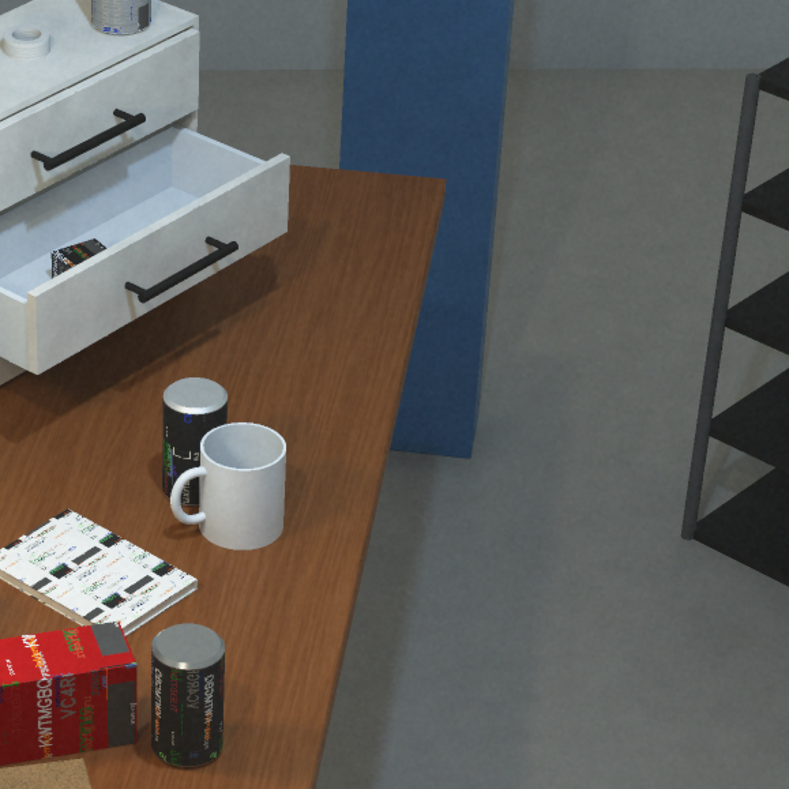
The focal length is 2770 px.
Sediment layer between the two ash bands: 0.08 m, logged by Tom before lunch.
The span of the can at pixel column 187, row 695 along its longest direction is 0.13 m.
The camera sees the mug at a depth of 2.76 m.
